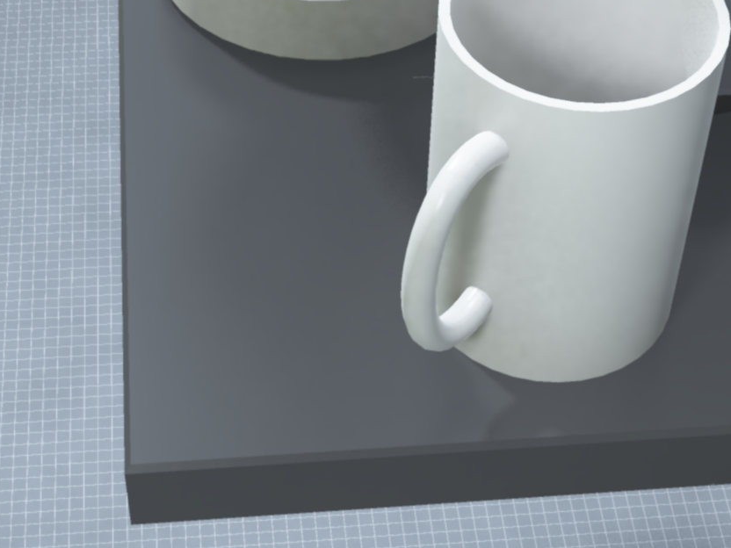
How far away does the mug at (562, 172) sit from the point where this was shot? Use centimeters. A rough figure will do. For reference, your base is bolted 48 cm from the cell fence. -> 50 cm
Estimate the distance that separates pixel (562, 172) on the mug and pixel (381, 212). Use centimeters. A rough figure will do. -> 12 cm
